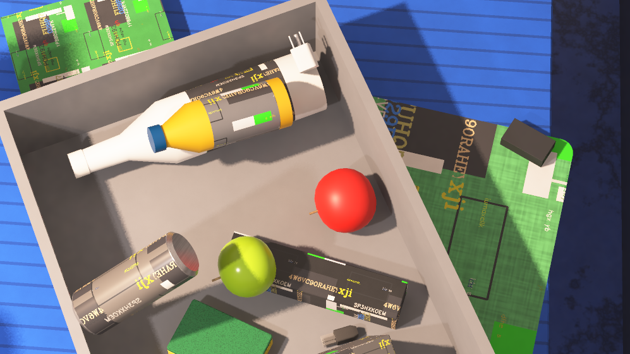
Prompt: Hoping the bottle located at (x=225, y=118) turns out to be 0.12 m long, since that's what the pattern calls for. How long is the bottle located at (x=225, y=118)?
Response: 0.16 m or so.

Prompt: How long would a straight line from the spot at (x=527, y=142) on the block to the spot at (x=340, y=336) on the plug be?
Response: ~0.33 m

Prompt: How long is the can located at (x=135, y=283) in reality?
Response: Around 0.14 m, longest side.

